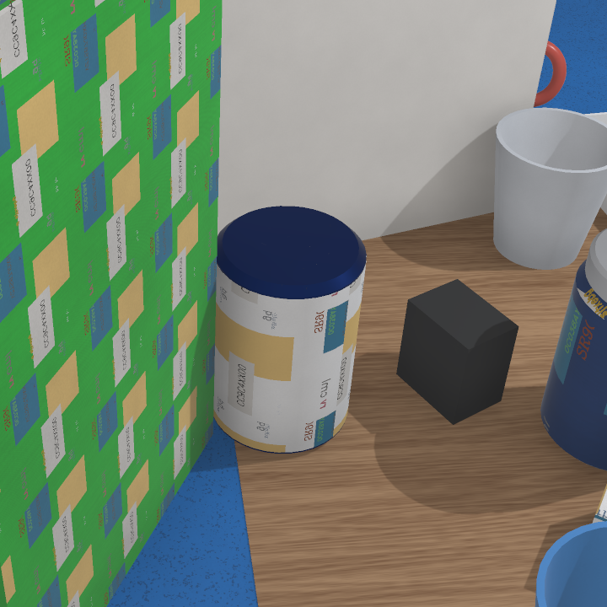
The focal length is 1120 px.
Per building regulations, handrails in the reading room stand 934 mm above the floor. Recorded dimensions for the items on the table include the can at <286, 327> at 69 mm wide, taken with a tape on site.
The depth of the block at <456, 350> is 578 mm.
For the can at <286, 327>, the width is 69 mm.
